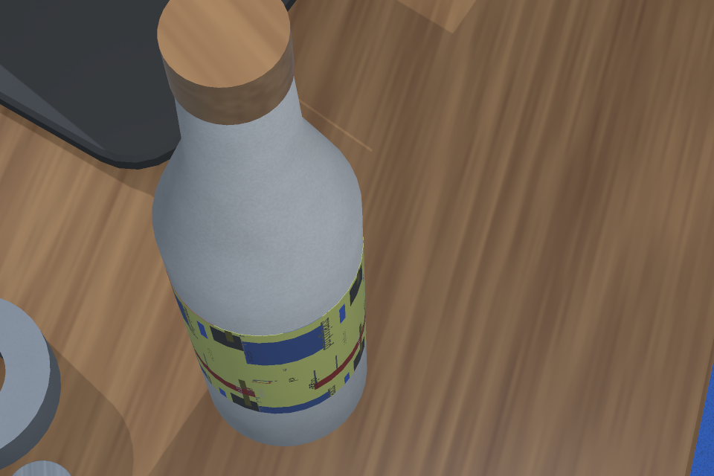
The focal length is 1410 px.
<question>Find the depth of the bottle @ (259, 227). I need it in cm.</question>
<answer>~36.9 cm.</answer>
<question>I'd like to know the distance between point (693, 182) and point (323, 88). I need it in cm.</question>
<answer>~15.3 cm.</answer>
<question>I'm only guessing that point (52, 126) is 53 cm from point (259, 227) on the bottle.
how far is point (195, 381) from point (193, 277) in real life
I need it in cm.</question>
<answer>~14.5 cm.</answer>
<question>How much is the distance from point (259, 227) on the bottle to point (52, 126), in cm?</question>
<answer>~22.1 cm.</answer>
